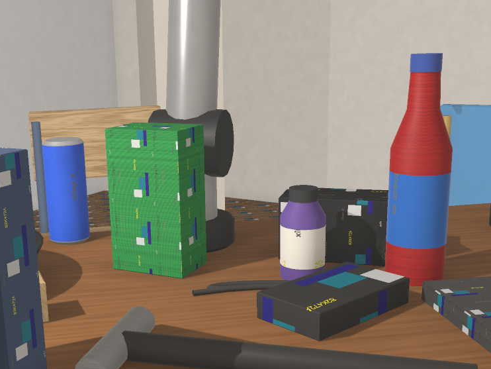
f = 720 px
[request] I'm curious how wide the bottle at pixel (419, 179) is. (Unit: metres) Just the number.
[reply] 0.058
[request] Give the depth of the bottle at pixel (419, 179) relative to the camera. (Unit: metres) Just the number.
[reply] 0.714
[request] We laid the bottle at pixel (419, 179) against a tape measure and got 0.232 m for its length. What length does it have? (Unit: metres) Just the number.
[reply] 0.232
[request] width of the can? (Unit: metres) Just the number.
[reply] 0.051
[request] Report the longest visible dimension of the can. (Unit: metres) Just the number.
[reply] 0.137
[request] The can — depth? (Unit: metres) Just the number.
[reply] 0.916
